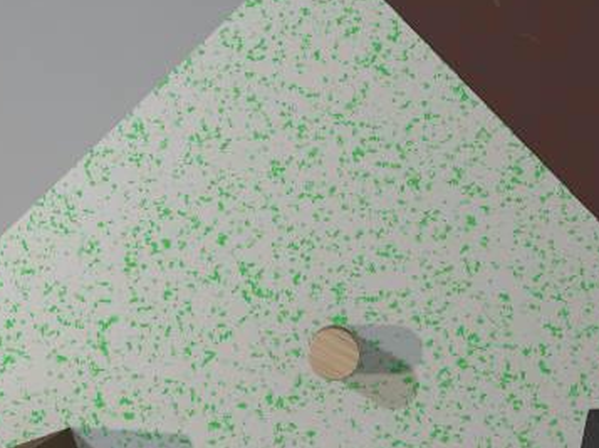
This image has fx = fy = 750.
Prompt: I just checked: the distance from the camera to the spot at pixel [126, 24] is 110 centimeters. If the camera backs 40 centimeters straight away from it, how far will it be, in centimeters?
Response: 150 centimeters.

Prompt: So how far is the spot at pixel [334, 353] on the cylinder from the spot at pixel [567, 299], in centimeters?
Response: 10.5 centimeters.

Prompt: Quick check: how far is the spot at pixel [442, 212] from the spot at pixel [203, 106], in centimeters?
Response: 11.6 centimeters.

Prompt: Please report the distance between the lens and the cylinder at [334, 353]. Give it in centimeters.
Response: 30.5 centimeters.

